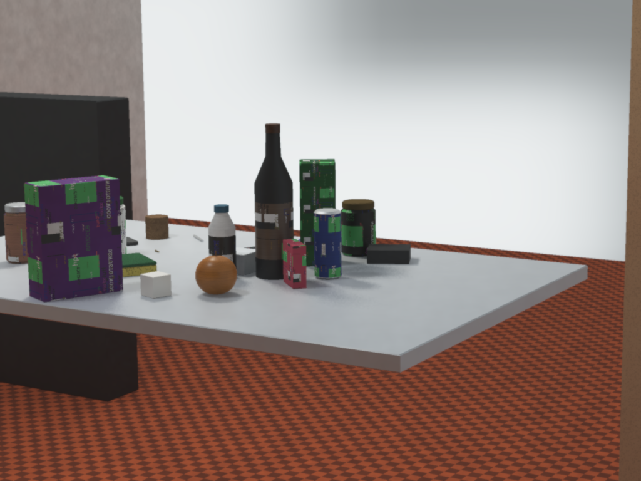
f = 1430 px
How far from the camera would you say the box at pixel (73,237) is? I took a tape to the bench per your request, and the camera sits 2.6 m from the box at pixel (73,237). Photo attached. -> 2.6 m.
